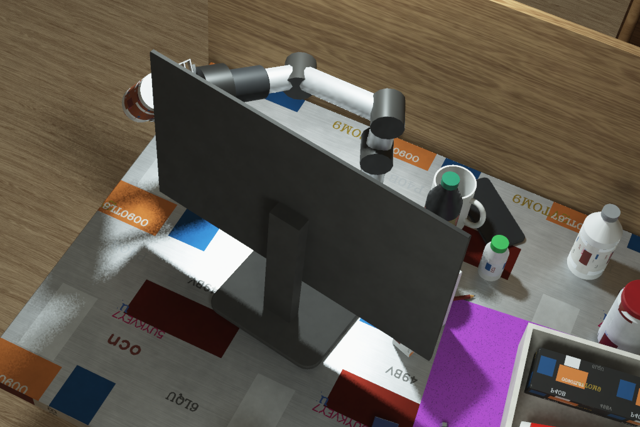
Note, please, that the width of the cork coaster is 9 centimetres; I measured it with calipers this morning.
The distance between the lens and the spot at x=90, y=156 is 320 centimetres.
